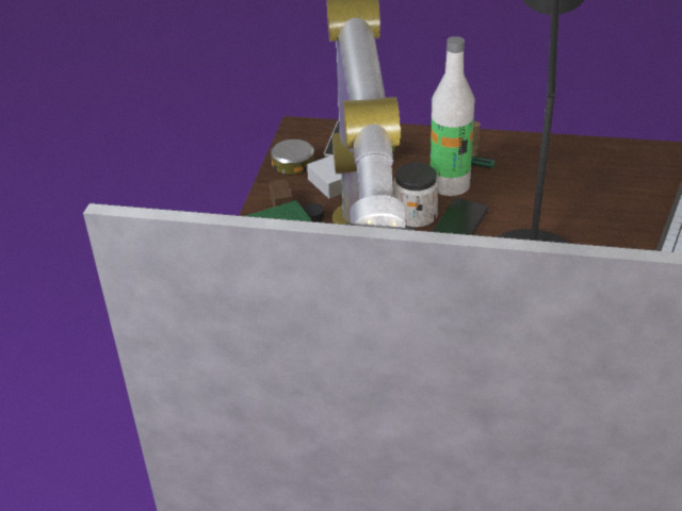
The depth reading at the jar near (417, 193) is 1.72 m.
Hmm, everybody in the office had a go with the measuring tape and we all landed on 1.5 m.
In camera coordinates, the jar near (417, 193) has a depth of 1.5 m.
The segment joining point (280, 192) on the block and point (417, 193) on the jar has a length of 0.23 m.
